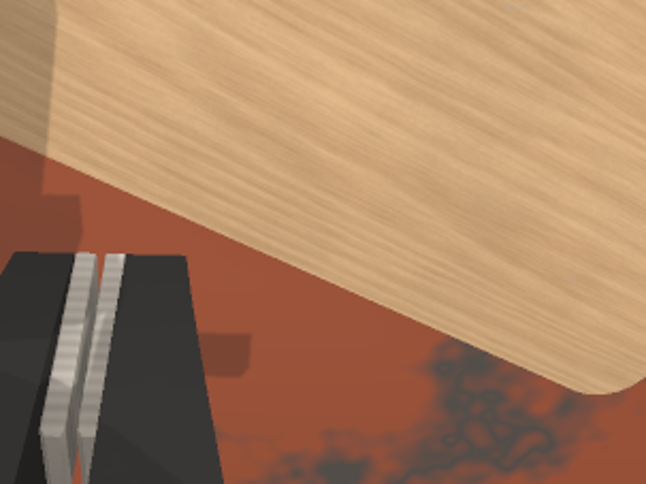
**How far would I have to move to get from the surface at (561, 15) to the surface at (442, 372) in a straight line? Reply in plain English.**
3.4 inches

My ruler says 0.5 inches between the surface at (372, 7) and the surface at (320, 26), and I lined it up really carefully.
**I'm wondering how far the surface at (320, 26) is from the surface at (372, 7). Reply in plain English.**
Using the given value, 0.5 inches.

